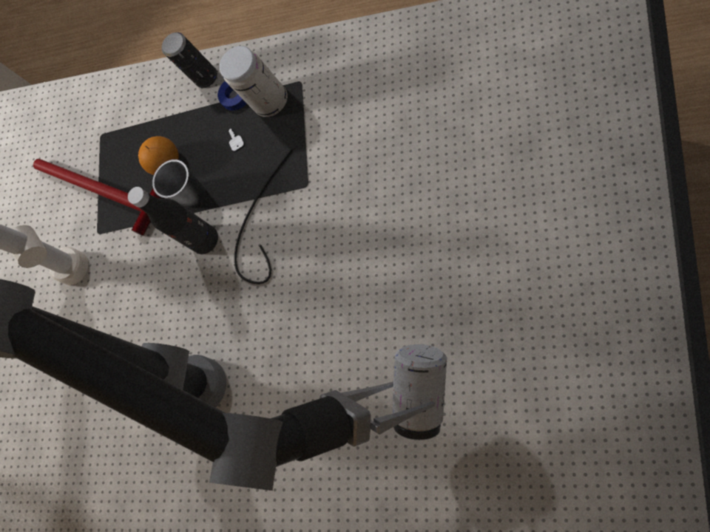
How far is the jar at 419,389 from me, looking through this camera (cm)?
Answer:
118.7 cm
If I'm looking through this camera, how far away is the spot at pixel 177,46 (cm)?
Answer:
158.7 cm
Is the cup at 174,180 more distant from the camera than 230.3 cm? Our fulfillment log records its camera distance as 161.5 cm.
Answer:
no
